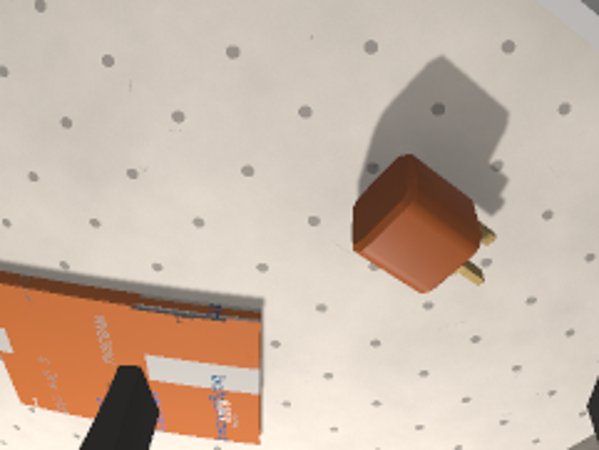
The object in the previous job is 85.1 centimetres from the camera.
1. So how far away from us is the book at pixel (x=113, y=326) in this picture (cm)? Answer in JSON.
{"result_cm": 32}
